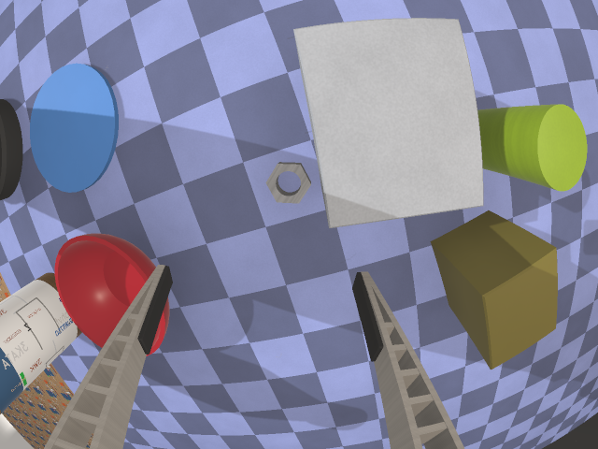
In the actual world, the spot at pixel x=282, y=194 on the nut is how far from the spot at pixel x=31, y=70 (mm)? 214
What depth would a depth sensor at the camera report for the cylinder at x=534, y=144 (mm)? 74
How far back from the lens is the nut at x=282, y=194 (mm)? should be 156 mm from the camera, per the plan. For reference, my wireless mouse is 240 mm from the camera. 145
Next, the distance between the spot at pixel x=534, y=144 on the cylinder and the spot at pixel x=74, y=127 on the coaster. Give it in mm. 234
